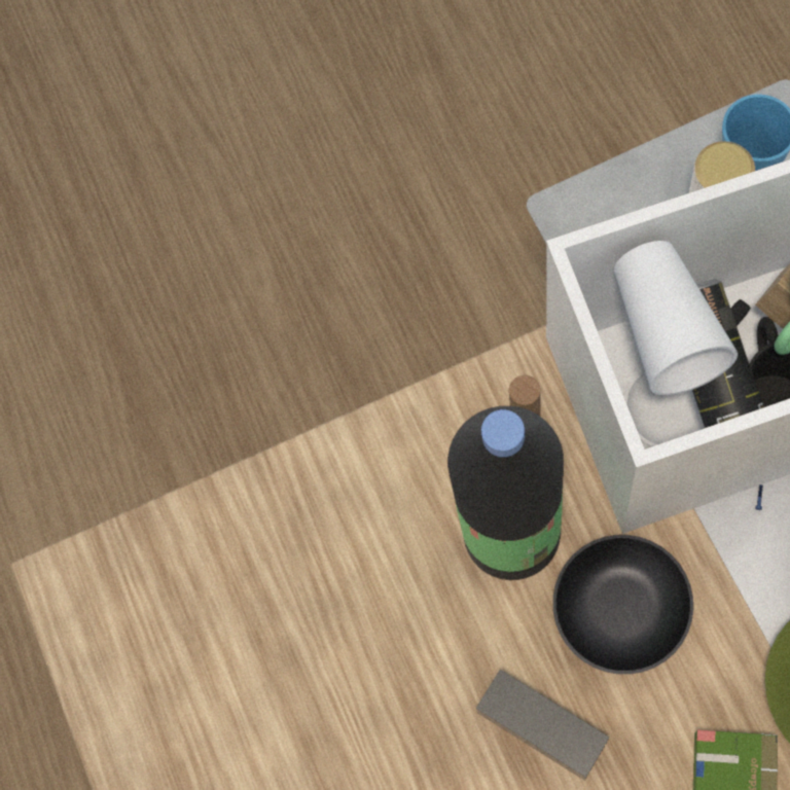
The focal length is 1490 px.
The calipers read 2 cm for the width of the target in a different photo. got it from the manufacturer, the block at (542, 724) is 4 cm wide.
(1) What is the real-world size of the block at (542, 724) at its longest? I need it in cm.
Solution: 11 cm end to end.
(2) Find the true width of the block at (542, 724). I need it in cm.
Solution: 4 cm, as you mentioned.
